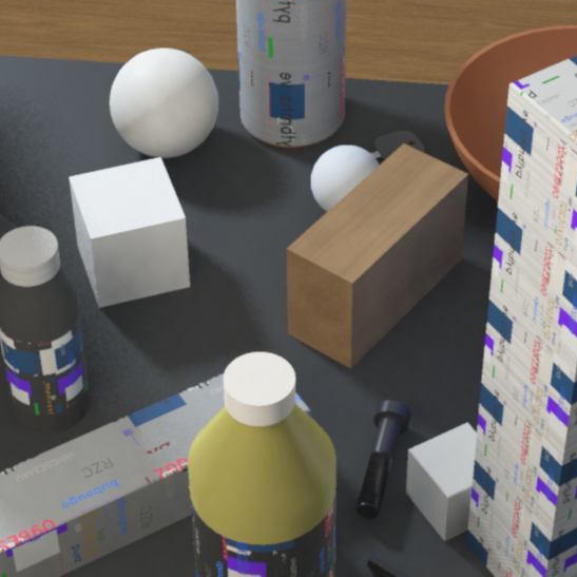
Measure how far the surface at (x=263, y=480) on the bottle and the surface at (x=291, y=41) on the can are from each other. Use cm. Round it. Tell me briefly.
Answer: Straight line: 38cm.
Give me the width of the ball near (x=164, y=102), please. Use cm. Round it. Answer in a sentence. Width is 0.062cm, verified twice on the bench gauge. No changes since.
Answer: Roughly 7cm. The 0.062cm figure must have the wrong number or unit.
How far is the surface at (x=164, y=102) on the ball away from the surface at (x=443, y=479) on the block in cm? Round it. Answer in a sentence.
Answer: It comes to 31cm.
